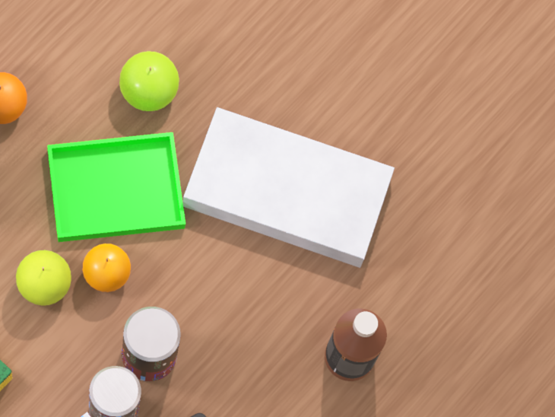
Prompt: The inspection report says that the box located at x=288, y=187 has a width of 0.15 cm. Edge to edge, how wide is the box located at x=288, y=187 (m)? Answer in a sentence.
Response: I think there's been a mix-up: it looks like 0.15m, not 0.15 cm.

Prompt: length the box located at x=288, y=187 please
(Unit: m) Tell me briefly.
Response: Estimated 0.26m.

